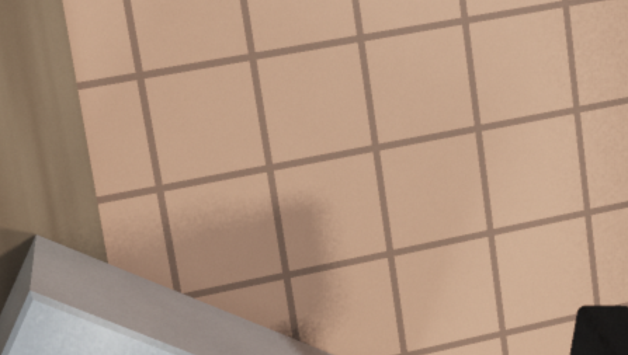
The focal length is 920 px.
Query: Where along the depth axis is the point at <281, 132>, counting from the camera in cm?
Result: Approx. 16.6 cm
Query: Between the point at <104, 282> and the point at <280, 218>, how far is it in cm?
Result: Approx. 3.8 cm
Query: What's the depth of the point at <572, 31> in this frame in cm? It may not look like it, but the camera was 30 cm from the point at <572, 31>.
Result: 30 cm
